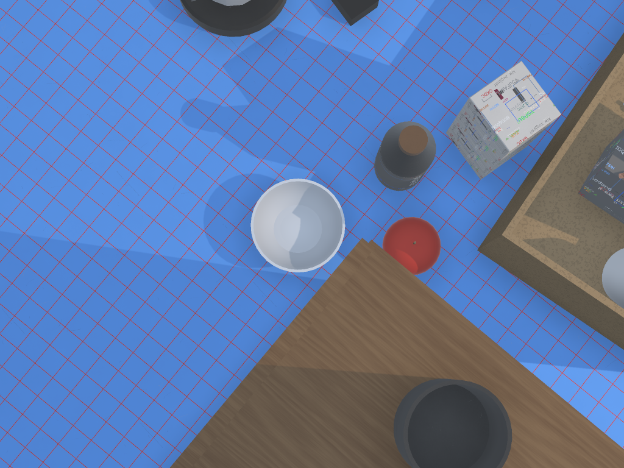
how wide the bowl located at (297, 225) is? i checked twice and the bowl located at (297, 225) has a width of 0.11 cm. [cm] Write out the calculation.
0.11 cm can't be right, so I'll go by the picture.
Distance from the camera ~ 139.7 cm
Endpoints: (251, 225), (344, 225)
Size in the image = 344 - 251 = 93 px
Focal length ~ 1220 px
Physical size = distance from the camera * size in the image / focal length = 139.7 * 93 / 1220 = 10.6 cm
